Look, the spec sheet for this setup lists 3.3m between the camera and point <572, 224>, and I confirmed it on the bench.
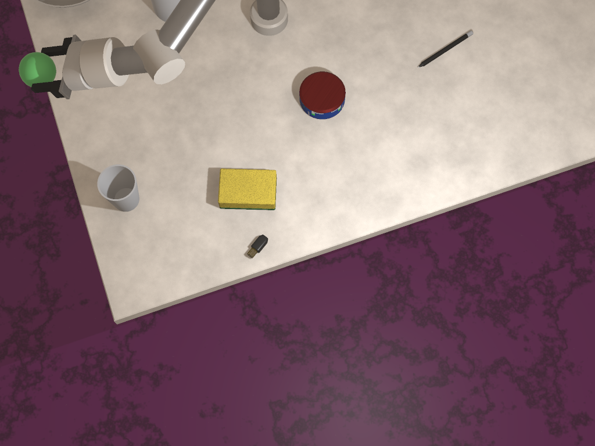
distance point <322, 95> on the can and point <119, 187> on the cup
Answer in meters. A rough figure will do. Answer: 0.6m
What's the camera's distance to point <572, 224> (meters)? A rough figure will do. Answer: 3.3m
